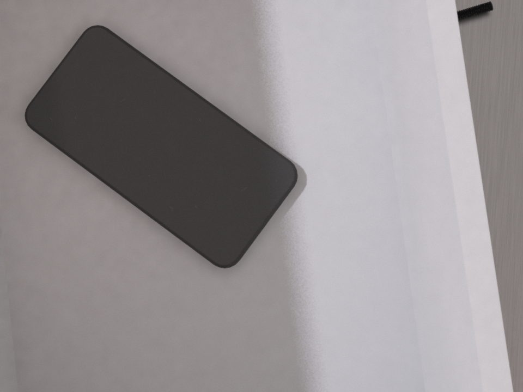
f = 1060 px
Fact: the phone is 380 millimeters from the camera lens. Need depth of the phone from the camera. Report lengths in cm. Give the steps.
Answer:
Depth = 38.0 cm (given)
Answer: 38.0 cm
